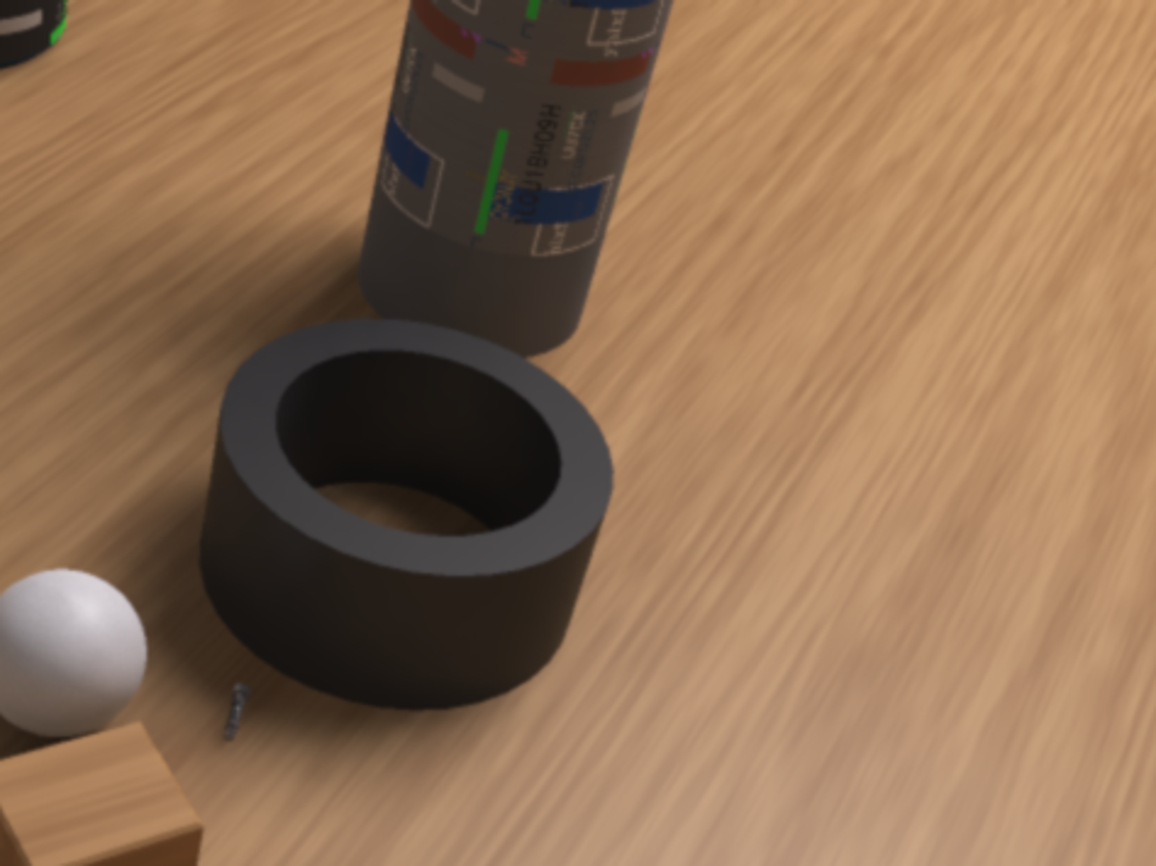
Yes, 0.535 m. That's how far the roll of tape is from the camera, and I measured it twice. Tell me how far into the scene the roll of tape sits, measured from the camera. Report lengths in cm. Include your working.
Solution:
Depth = 53.5 cm (from the question)
There's nothing to calculate: the depth is 53.5 cm.
